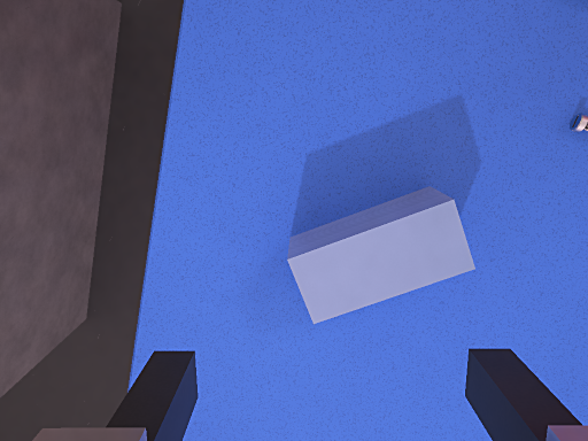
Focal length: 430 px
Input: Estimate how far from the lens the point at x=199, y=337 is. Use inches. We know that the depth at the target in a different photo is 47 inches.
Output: 13
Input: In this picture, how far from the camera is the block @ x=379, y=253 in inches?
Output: 10
